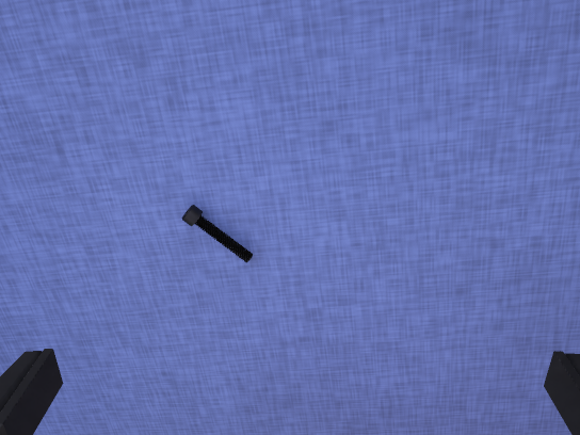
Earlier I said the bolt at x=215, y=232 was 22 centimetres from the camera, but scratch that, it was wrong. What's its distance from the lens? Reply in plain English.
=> In camera coordinates, the bolt at x=215, y=232 has a depth of 25 centimetres.
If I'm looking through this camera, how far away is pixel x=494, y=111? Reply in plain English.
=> The distance between the lens and pixel x=494, y=111 is 22 centimetres.
